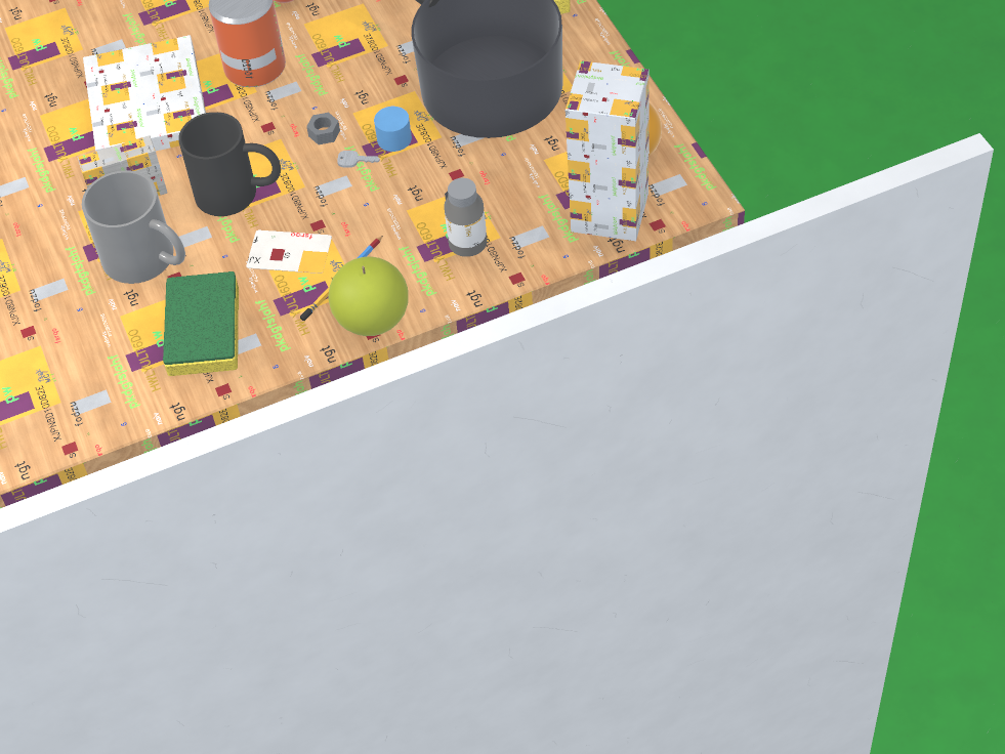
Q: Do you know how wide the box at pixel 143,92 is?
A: 0.13 meters
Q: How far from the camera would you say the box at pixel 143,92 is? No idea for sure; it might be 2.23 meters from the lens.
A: 2.25 meters
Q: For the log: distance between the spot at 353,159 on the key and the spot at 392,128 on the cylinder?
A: 0.06 meters
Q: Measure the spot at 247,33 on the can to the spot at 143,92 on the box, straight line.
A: 0.15 meters
